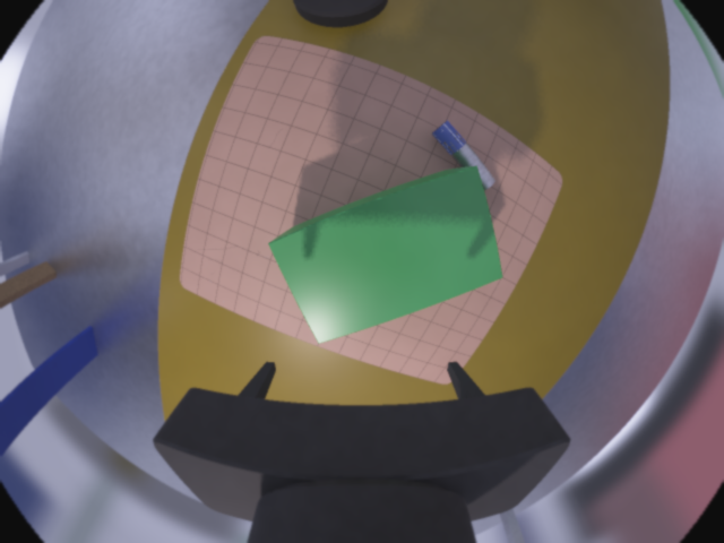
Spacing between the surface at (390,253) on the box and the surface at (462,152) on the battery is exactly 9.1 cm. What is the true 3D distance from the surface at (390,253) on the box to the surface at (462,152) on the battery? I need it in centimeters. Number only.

9.1

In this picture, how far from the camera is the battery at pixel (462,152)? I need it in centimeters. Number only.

15.5

